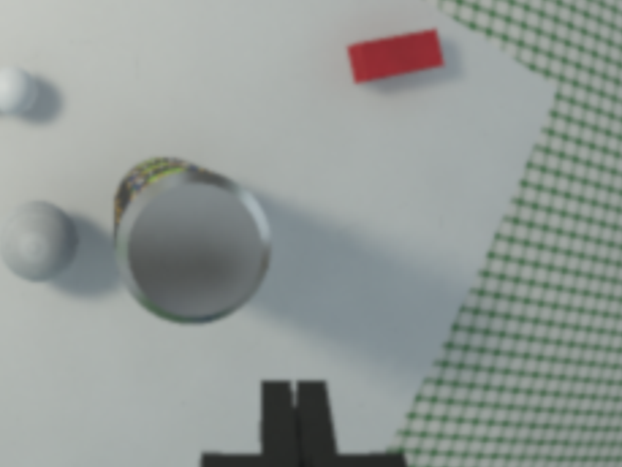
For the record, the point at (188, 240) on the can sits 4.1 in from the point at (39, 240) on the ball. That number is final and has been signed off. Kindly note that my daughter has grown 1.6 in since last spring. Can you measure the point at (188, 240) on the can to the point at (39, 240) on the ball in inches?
Between the point at (188, 240) on the can and the point at (39, 240) on the ball, the distance is 4.1 in.
